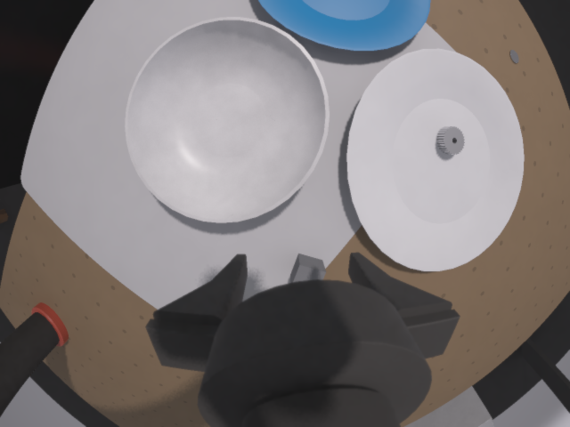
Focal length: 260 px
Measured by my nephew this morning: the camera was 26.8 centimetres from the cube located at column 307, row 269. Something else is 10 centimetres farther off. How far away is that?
36.8 centimetres
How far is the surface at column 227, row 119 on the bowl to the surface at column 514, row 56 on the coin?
around 42.3 centimetres
